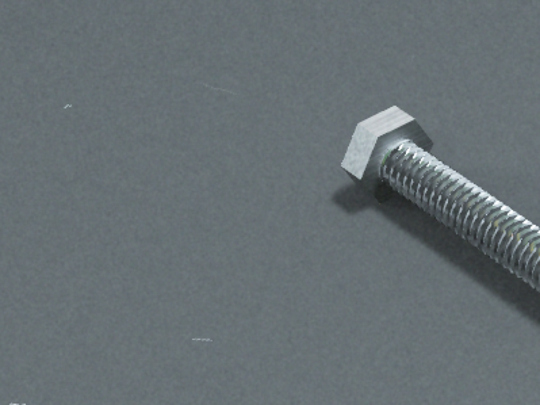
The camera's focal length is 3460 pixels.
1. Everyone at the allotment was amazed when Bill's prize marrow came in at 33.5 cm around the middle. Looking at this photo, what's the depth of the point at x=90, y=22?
approx. 57.4 cm
